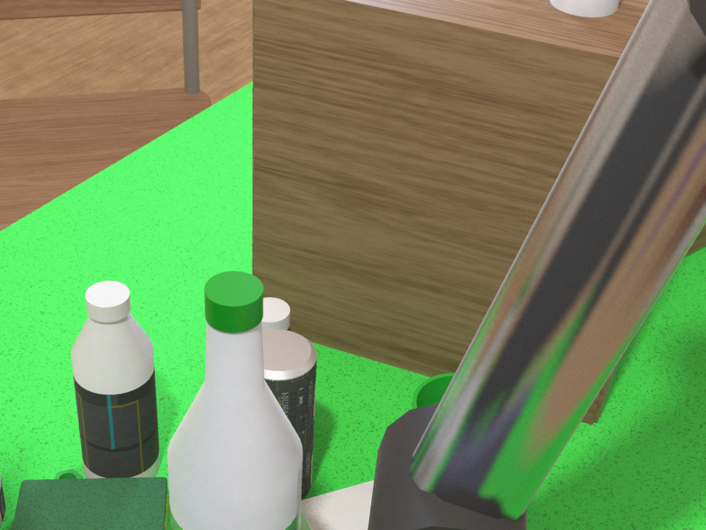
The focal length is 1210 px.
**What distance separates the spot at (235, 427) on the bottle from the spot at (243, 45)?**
114.7 inches

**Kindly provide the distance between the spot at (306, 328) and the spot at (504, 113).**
11.3 inches

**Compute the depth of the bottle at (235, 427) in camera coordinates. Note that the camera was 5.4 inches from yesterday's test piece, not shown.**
25.3 inches

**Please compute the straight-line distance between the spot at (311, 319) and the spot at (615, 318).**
20.3 inches

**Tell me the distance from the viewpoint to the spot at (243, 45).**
136.1 inches

